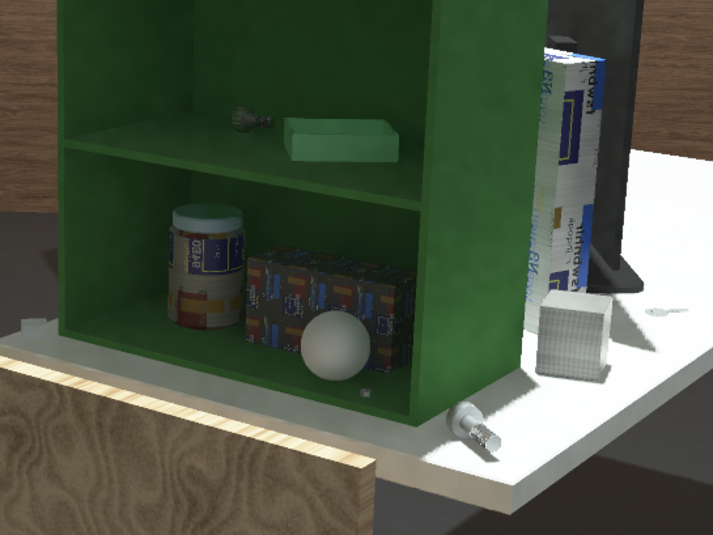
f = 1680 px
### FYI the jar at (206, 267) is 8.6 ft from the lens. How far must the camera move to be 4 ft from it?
It works out to 4.6 ft.

